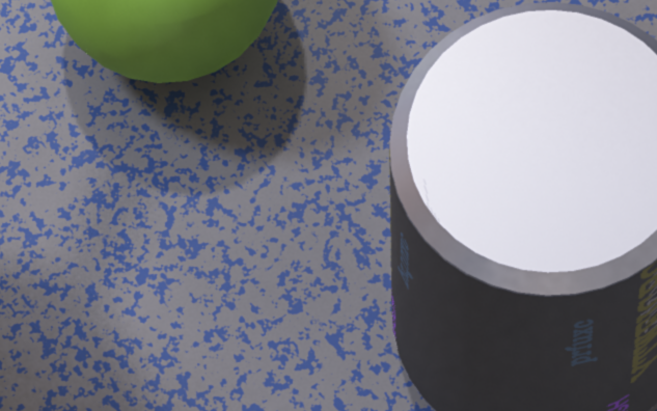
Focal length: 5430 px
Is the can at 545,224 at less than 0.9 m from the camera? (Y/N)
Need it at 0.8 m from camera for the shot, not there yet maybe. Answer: N
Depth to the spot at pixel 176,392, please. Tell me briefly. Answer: Estimated at 1.3 m.
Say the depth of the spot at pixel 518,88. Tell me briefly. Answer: Estimated at 1.3 m.
